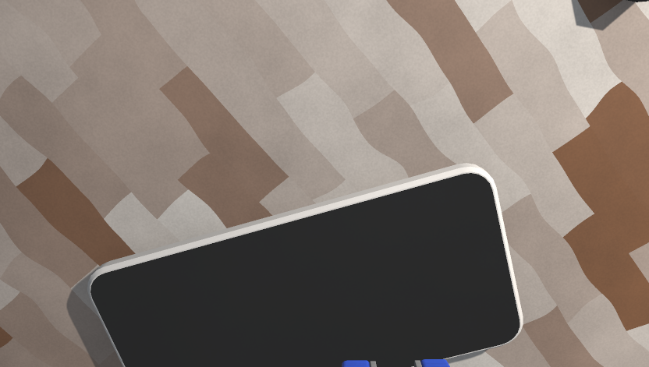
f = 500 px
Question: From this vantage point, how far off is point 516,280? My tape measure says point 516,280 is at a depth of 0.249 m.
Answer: 0.249 m

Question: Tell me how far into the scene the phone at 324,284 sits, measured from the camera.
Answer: about 0.239 m

